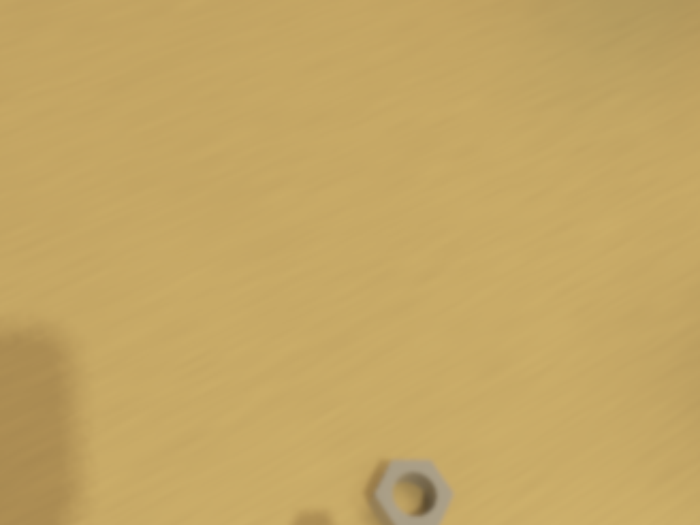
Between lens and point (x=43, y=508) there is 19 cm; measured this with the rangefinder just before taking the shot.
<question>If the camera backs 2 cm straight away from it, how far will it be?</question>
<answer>21 cm.</answer>
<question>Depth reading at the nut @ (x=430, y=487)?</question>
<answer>20.1 cm.</answer>
